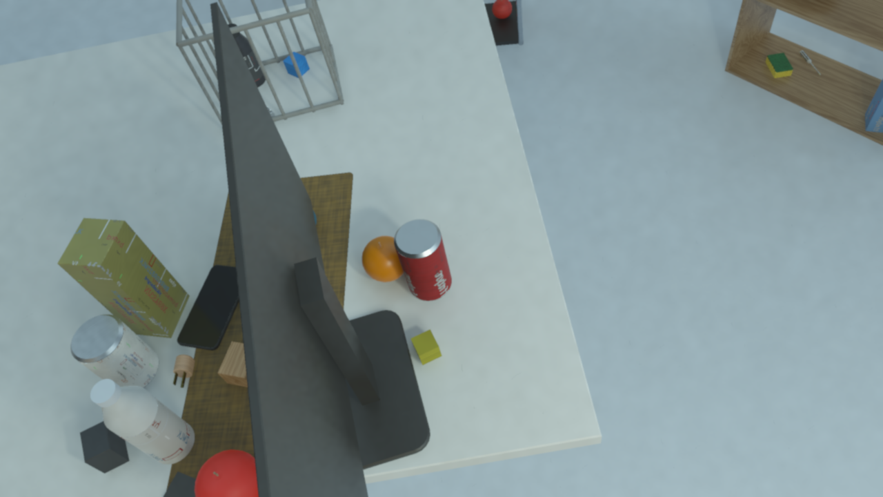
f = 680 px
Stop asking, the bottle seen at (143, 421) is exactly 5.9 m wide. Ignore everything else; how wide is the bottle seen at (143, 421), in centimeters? About 5.9 cm, going by the photo. Is 5.9 m a typo?
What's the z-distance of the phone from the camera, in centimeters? I'd say 104.6 cm.
